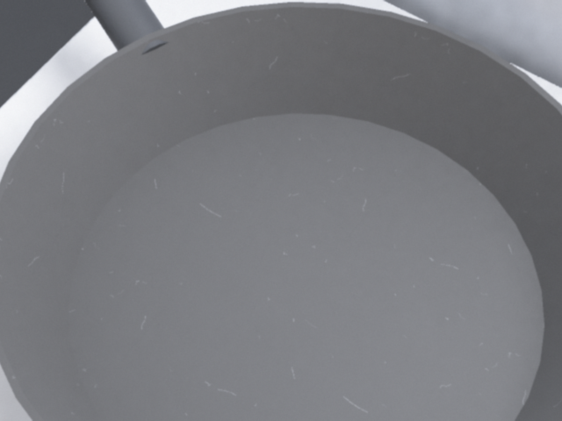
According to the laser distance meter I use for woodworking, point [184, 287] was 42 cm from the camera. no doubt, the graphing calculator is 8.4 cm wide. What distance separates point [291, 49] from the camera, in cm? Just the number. 45
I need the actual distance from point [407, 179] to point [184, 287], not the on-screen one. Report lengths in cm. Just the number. 8.3
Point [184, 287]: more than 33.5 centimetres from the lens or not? yes
